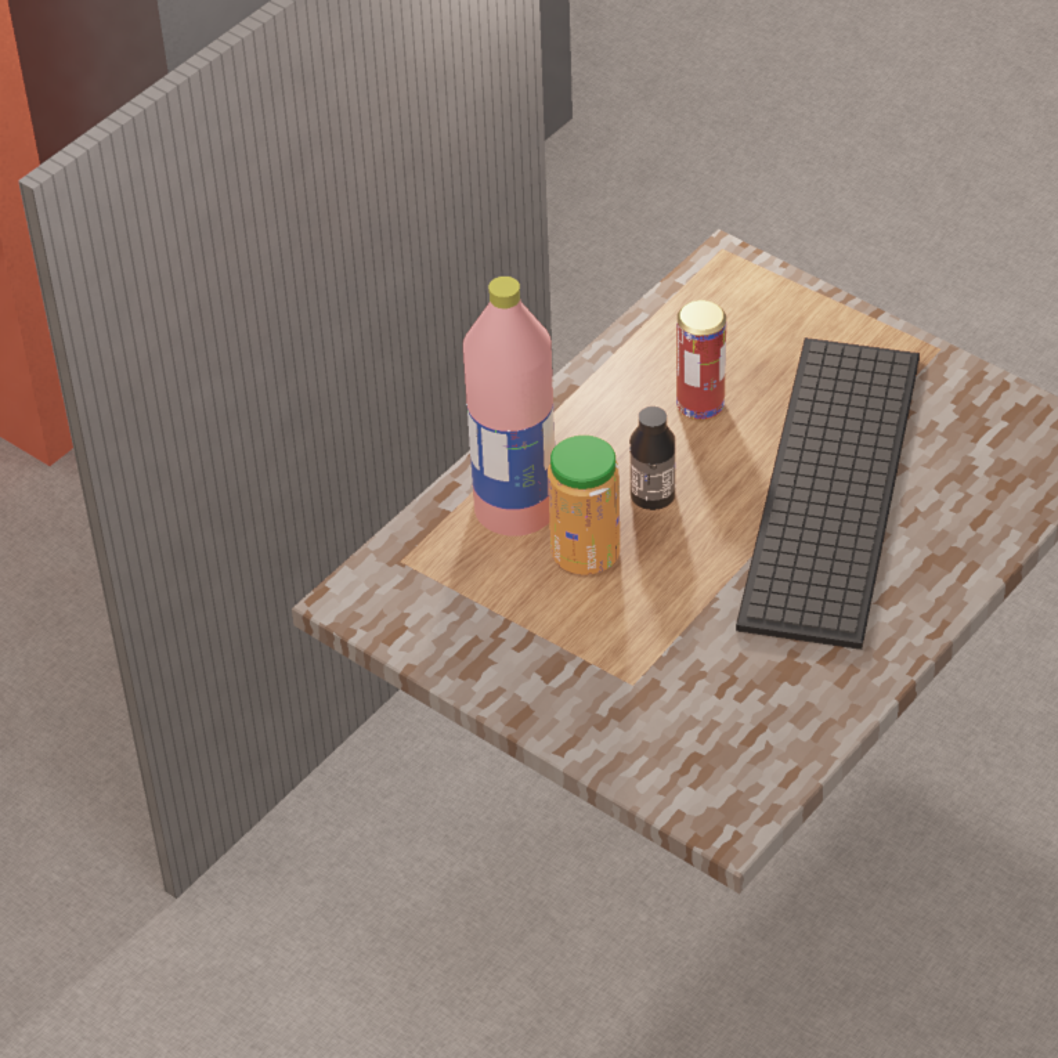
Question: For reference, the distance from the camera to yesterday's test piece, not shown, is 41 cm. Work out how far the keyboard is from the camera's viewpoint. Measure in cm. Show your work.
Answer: Real size ~ 12.9 cm
Edges: (770, 480), (889, 504)
Apparent size = sqrt((889 - 770)**2 + (504 - 480)**2) = 121 px
Focal length ~ 2950 px
Distance from the camera = focal length * real size / apparent size = 2950 * 12.9 / 121 = 314.5 cm
